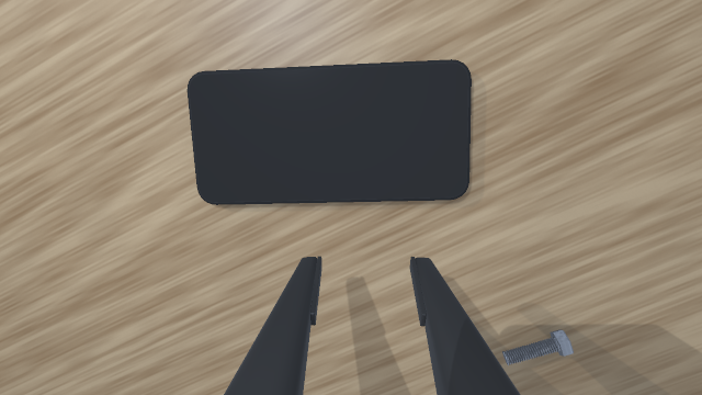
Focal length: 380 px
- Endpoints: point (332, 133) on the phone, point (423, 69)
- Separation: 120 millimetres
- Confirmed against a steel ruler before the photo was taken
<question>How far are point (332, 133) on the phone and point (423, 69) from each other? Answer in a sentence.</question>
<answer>The 3D distance between point (332, 133) on the phone and point (423, 69) comes to 120 millimetres.</answer>
